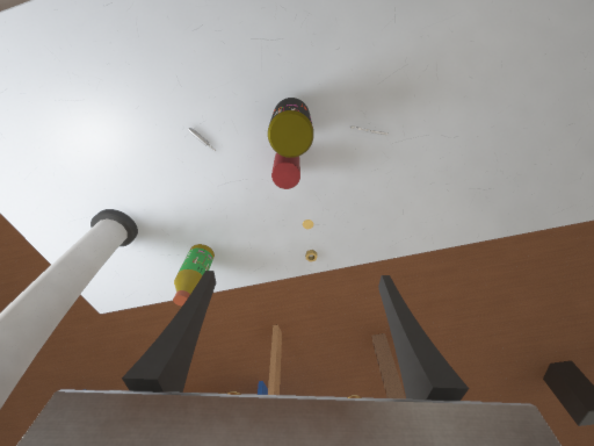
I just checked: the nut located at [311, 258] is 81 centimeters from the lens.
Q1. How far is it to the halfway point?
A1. That would be 40.5 centimeters.

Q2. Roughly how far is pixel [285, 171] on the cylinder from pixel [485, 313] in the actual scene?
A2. 244.9 centimeters

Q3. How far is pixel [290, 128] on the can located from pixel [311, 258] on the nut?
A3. I get 44.1 centimeters.

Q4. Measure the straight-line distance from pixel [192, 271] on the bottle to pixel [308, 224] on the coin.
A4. Straight line: 32.9 centimeters.

